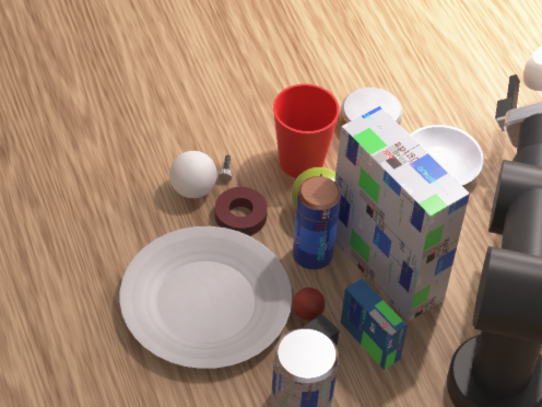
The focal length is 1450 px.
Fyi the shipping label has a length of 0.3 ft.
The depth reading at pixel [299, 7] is 7.1 ft.
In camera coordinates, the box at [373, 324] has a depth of 5.7 ft.
